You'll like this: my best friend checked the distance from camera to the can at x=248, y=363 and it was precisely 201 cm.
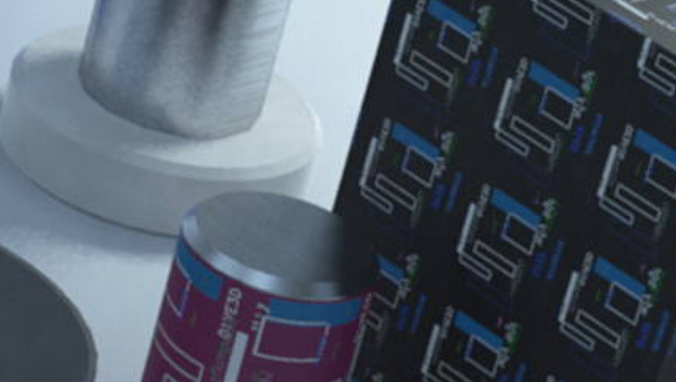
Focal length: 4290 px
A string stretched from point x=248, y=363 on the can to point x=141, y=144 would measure 32 cm.
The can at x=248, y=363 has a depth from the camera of 201 cm.
